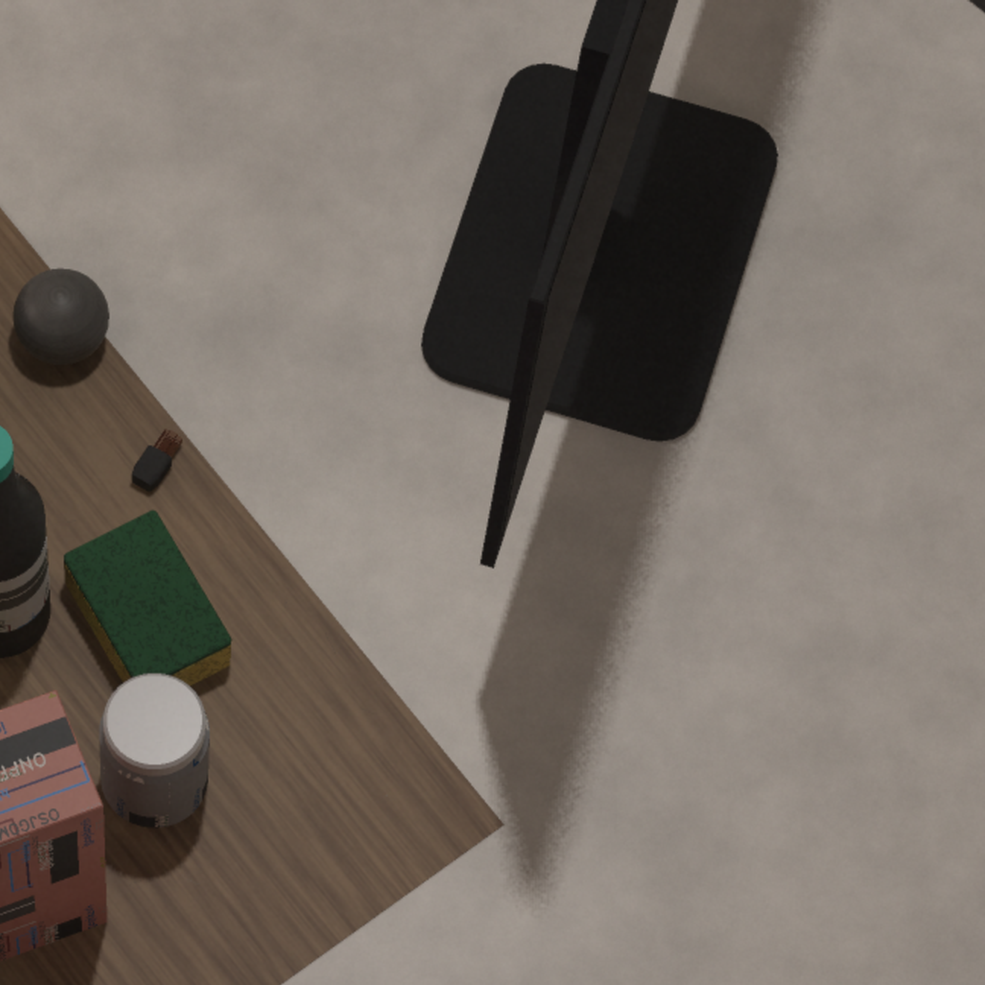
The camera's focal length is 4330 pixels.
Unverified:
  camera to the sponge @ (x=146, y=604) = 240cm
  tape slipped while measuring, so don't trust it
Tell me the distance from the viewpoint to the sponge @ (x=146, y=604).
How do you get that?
Real size ~ 10.0 cm
Edges: (104, 534), (191, 684)
Size in pixels = sqrt((191 - 104)**2 + (684 - 534)**2) = 173 px
Distance = focal length * real size / size in pixels = 4330 * 10.0 / 173 = 250.3 cm
